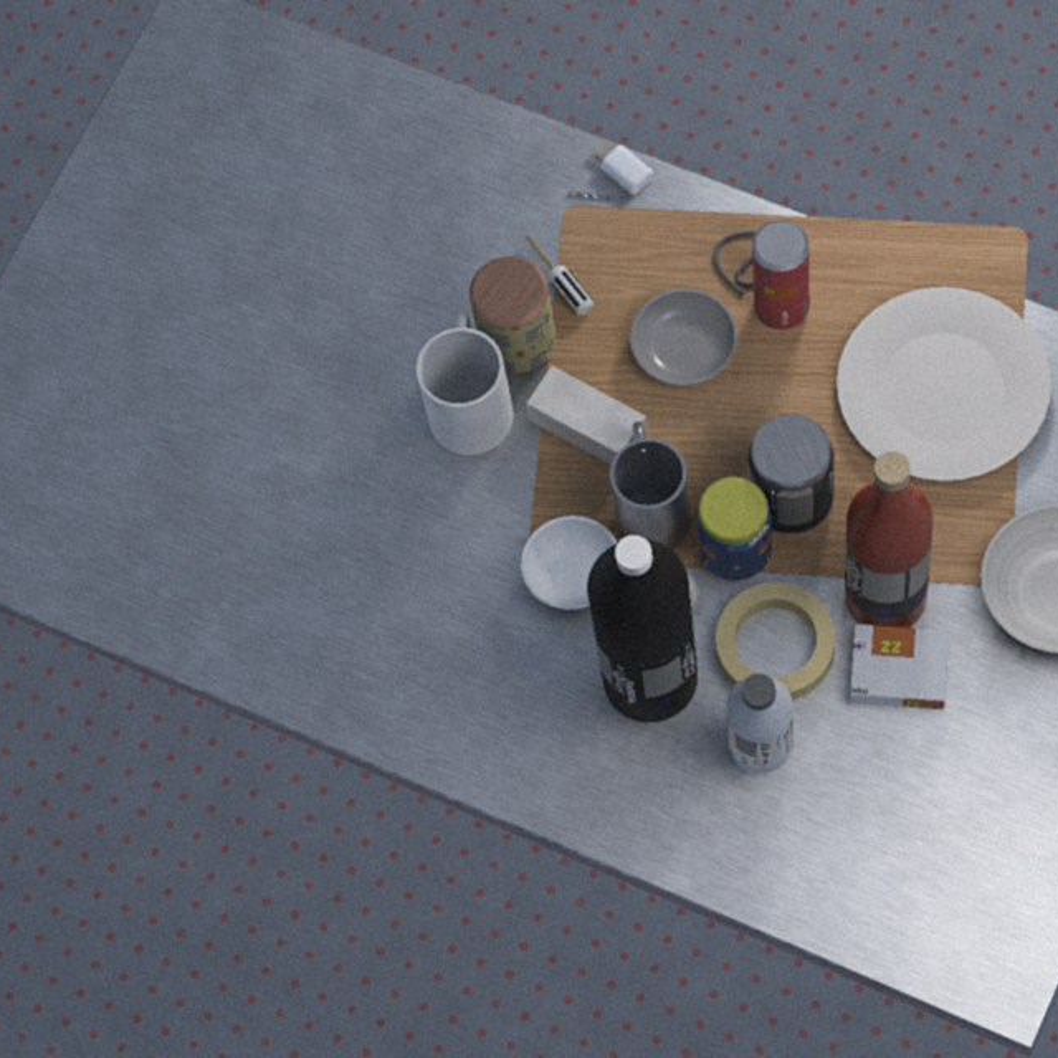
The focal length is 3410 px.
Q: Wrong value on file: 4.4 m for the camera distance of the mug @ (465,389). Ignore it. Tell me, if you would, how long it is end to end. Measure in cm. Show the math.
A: Distance from the camera ≈ 320.3 cm
Opposite edges: (450, 329), (481, 452)
Span in pixels = √((481 - 450)² + (452 - 329)²) = 127 px
Actual span = distance from the camera · span in pixels / focal length = 320.3 · 127 / 3410 = 11.9 cm
